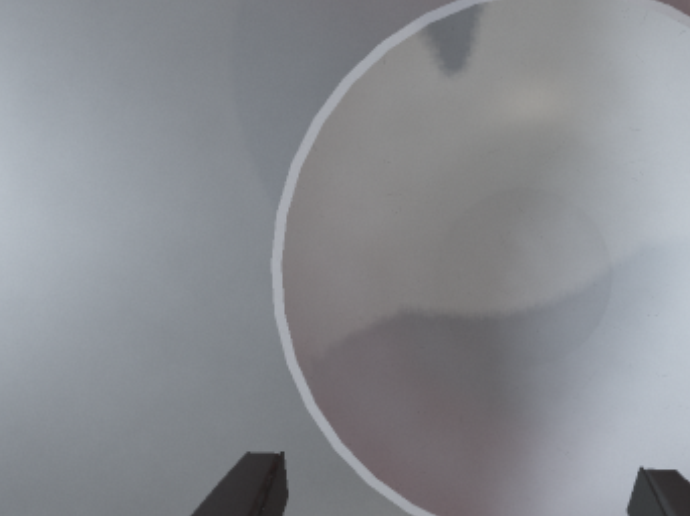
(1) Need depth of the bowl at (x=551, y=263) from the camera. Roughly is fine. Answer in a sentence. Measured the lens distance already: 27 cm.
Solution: That's given as 27 cm.
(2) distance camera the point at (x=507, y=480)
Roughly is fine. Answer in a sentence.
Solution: The camera is 24 cm from the point at (x=507, y=480).
